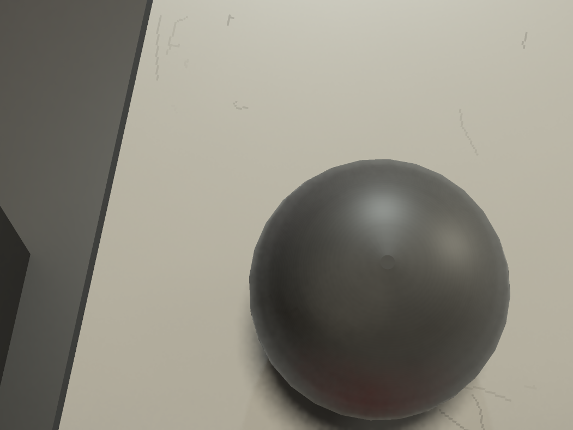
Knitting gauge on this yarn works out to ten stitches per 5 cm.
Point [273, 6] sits 49.5 cm from the camera.
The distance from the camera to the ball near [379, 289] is 40.9 cm.
